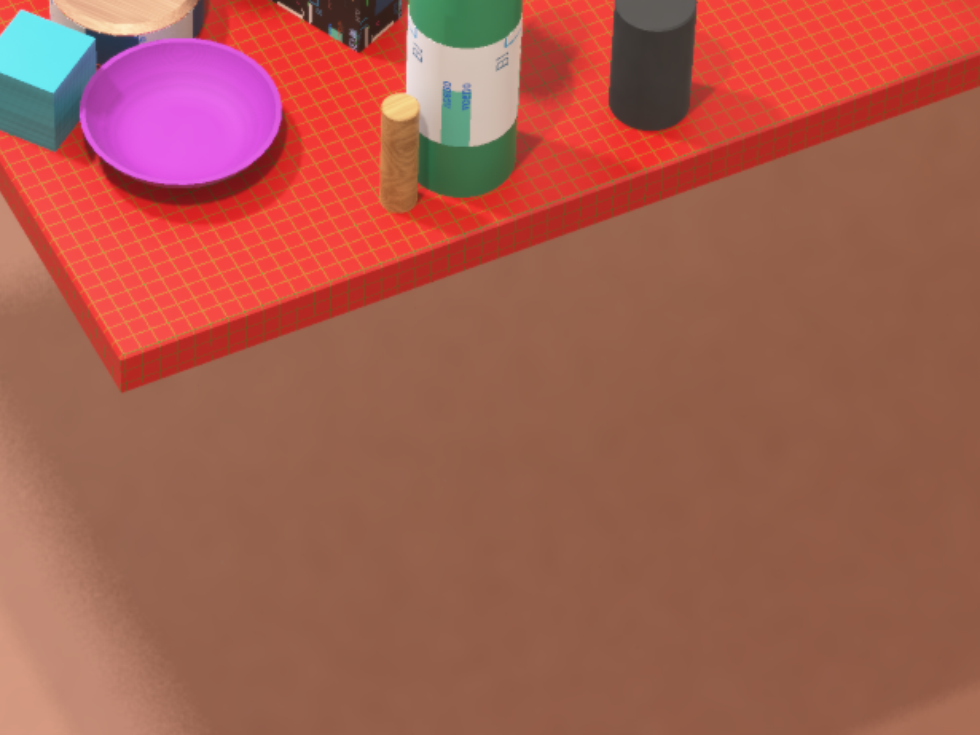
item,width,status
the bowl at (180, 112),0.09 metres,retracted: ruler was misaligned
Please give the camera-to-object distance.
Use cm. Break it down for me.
Actual size: about 10.8 cm
Opposite edges: (80, 113), (281, 113)
Size in the image = 281 - 80 = 201 px
Focal length: about 5840 px
Depth = focal length * actual size / size in the image = 5840 * 10.8 / 201 = 313.8 cm
